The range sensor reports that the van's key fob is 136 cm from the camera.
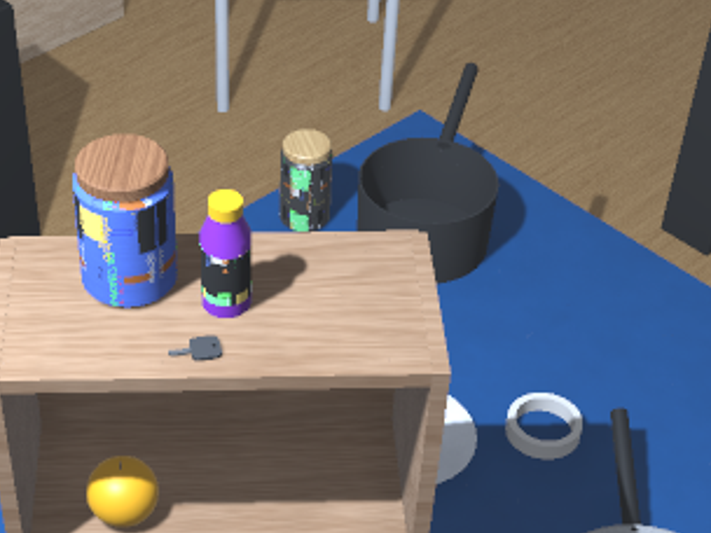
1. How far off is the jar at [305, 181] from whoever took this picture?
222 cm
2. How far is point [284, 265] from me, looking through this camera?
143 cm
